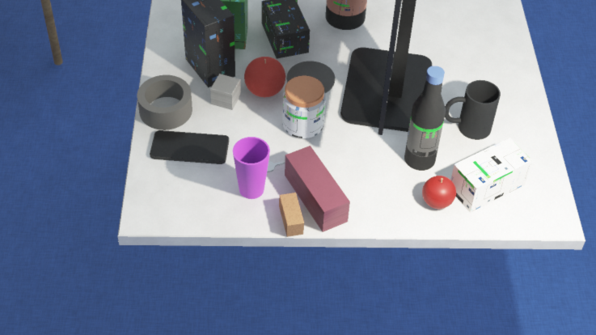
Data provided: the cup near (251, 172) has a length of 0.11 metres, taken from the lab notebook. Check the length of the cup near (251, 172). 0.11 metres
